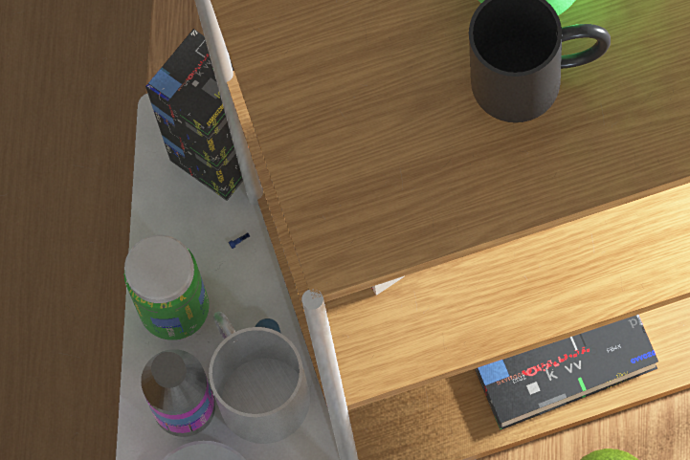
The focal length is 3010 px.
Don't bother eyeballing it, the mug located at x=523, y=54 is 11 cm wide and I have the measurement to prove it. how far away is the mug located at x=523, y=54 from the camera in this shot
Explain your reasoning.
Real size = 11.0 cm (as stated)
Endpoints: (474, 96), (556, 14)
Apparent size = √((556 − 474)² + (96 − 14)²) = 116 px
Distance from the camera = focal length × real size ÷ apparent size = 3010 × 11.0 ÷ 116 = 285.4 cm
